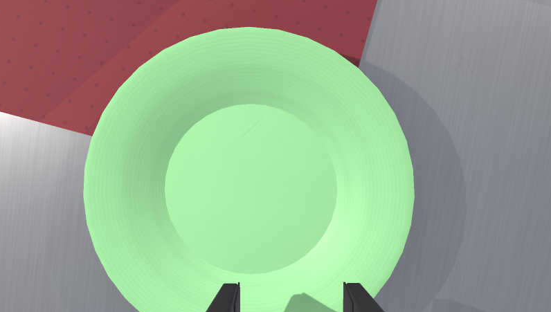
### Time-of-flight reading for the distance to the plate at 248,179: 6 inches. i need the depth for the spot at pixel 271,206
6 inches from the camera.

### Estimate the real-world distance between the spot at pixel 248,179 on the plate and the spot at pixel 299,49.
Straight line: 2 inches.

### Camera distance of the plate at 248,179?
It's 6 inches.

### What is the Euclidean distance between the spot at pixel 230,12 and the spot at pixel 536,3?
Straight line: 4.5 inches.

